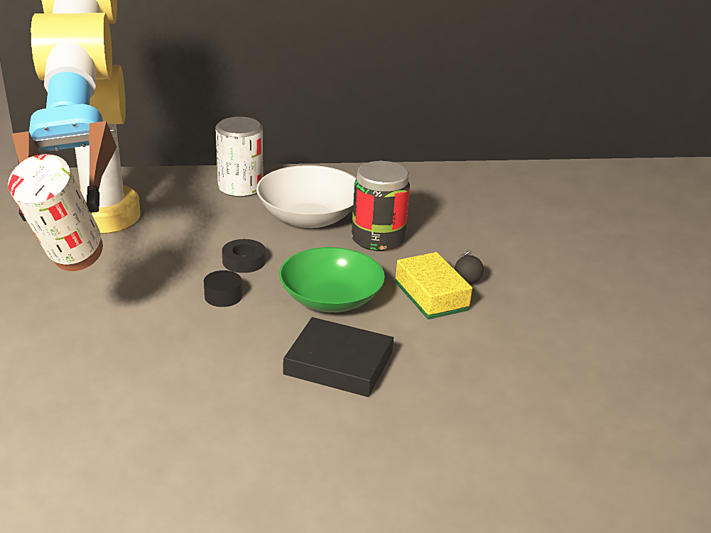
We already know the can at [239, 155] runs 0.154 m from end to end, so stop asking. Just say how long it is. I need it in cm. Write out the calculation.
True span ≈ 15.4 cm (your figure)
Answer: 15.4 cm
